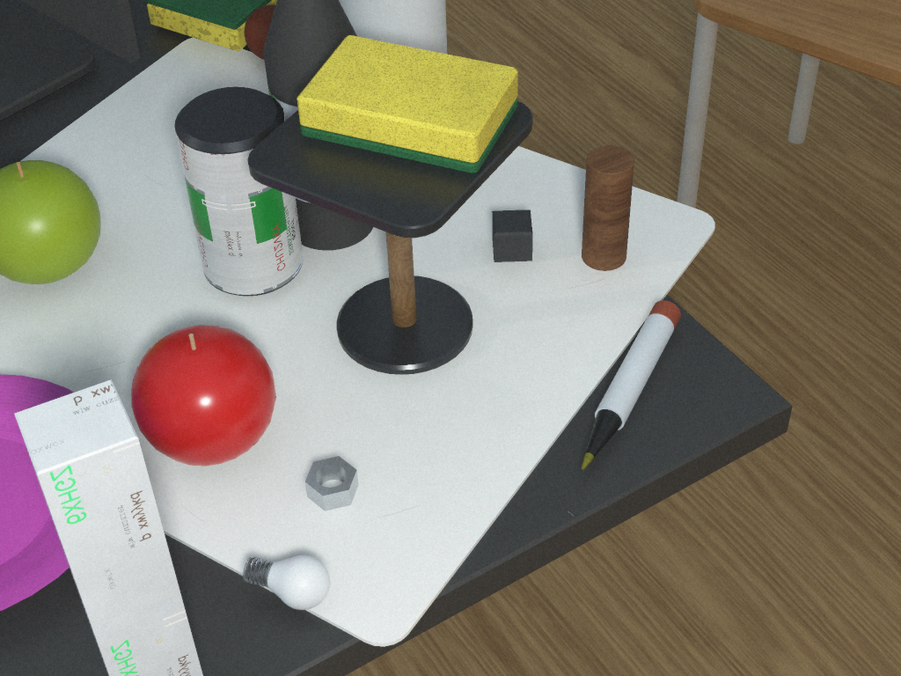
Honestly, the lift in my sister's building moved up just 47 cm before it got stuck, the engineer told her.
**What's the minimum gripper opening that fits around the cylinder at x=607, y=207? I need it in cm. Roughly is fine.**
Approximately 3 cm

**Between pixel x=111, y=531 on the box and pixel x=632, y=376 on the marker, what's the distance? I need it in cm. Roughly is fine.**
Approximately 35 cm

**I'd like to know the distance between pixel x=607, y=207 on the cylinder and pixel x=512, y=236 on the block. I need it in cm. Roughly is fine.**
Approximately 7 cm

